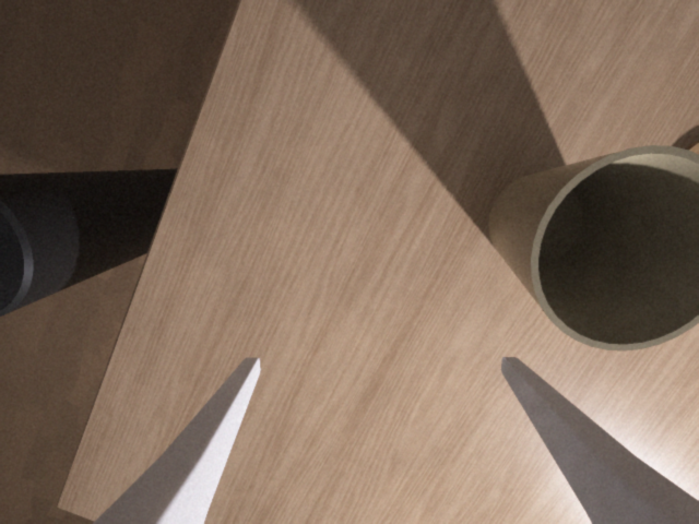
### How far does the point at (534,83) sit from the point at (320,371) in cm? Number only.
22.4

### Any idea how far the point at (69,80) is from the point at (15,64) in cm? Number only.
10.9

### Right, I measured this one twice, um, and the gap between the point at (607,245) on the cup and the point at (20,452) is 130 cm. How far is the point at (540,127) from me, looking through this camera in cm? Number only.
21.9

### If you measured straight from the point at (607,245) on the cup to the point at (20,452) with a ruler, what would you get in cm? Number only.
130

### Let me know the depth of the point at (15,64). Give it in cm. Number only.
76

